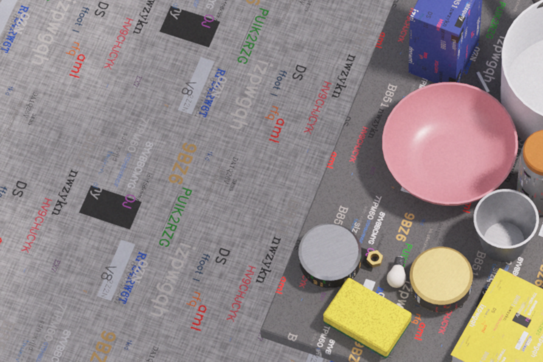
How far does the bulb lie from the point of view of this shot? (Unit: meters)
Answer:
About 3.89 metres.
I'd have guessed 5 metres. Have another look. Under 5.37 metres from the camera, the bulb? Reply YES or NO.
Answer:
YES.
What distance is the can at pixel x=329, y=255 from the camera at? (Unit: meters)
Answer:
About 3.89 metres.
